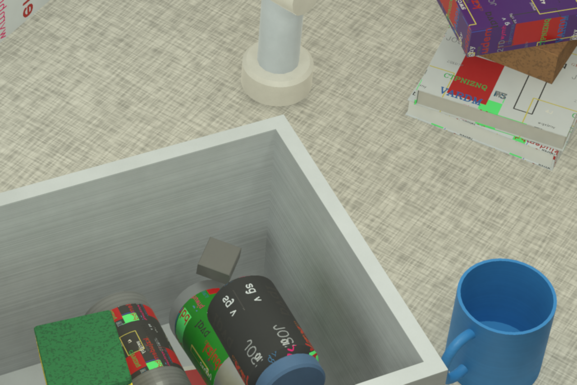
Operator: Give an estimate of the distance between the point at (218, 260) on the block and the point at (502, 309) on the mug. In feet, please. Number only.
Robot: 0.9
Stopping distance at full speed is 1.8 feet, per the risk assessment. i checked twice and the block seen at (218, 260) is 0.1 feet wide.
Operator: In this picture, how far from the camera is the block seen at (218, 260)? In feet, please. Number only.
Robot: 5.3
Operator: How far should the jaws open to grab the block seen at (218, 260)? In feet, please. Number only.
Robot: 0.1
